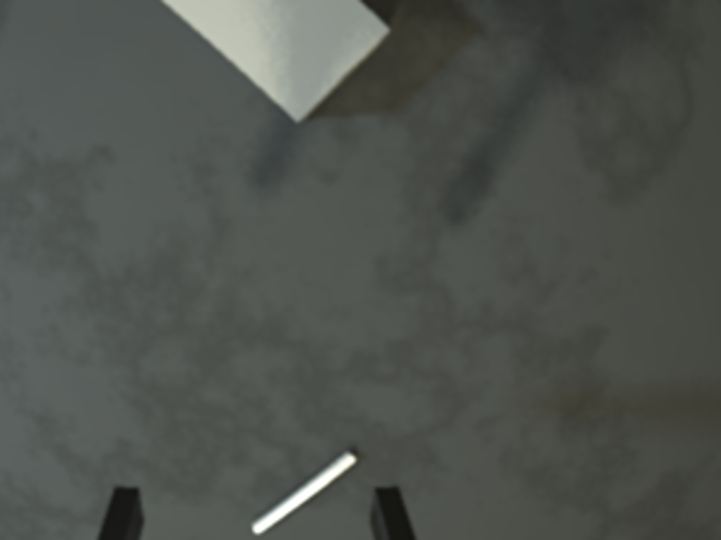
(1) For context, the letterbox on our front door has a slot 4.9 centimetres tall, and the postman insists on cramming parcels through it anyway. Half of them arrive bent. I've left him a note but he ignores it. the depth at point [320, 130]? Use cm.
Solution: ~17.6 centimeters
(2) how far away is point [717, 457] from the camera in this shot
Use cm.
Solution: ~21.7 centimeters
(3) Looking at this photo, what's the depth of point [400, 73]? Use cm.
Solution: ~17.1 centimeters
